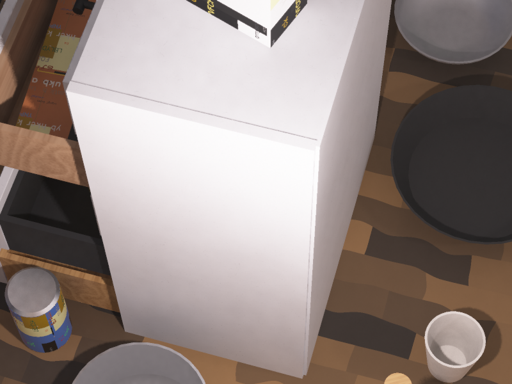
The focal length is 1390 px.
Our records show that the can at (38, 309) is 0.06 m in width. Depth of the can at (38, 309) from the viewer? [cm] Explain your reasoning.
Real size ≈ 6.0 cm (given)
Edge pixels: (13, 318), (64, 301)
Size in the image = sqrt((64 - 13)^2 + (318 - 301)^2) = 54 px
Depth = focal length * real size / size in the image = 1390 * 6.0 / 54 = 154.4 cm
